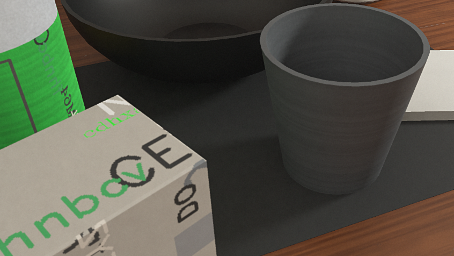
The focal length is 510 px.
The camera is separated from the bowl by 45 cm.
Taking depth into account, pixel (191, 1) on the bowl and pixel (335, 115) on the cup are 26 cm apart.
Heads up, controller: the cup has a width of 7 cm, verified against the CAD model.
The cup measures 7 cm across.
